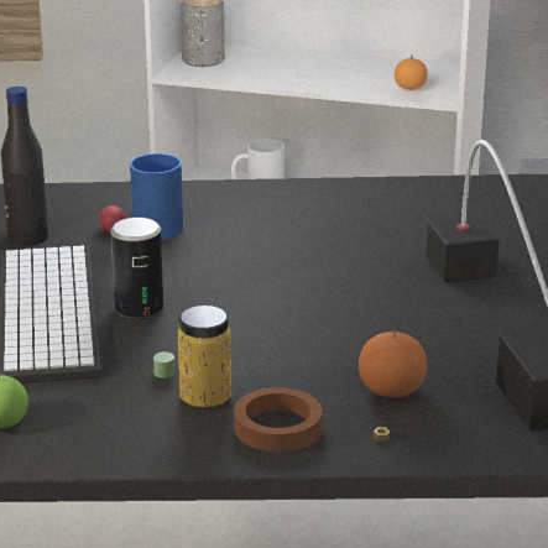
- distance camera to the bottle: 2.21 m
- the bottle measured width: 0.06 m
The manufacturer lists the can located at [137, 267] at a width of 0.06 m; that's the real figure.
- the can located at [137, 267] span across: 0.06 m
